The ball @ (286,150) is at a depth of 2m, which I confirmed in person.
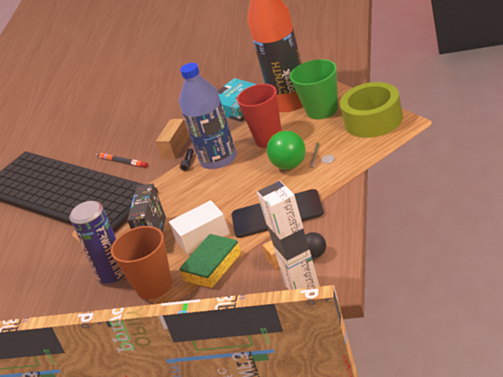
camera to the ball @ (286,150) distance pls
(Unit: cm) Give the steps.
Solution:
Distance = 200.0 cm (given)
So the depth is 200.0 cm.
